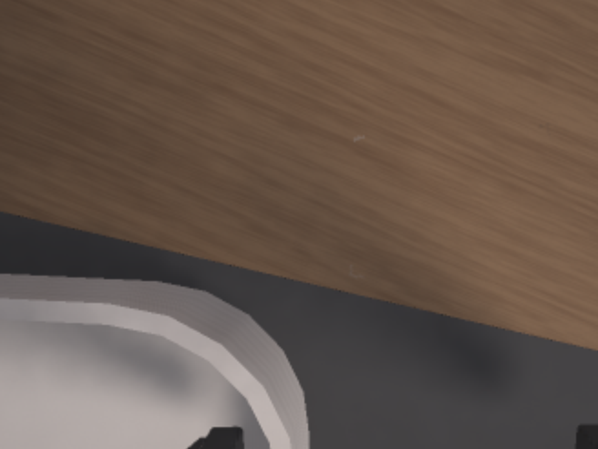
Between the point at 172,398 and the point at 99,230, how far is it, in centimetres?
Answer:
4.2 centimetres
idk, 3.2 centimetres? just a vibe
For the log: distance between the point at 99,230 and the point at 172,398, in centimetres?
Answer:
4.2 centimetres
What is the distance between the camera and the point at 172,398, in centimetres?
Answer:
12.7 centimetres
